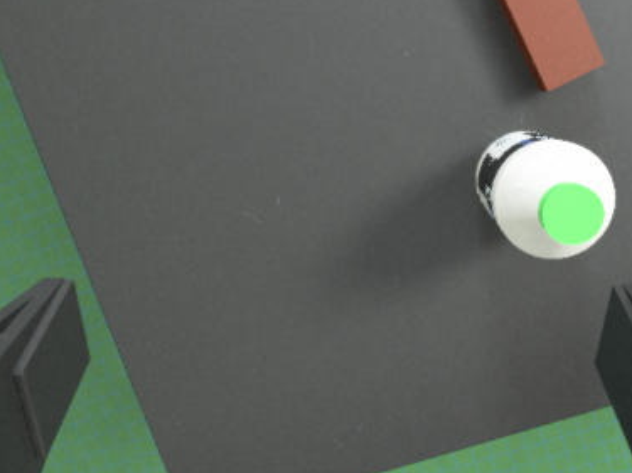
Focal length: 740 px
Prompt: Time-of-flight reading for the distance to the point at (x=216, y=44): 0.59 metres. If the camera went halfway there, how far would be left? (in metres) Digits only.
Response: 0.295

